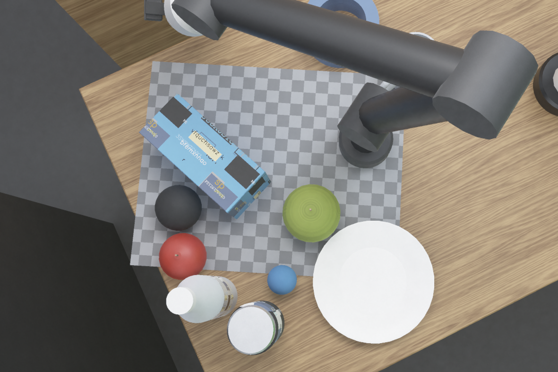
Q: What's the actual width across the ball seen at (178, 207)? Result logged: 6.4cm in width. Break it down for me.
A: Physical size = 6.4 cm (given)
There's nothing to calculate: the width is 6.4 cm.
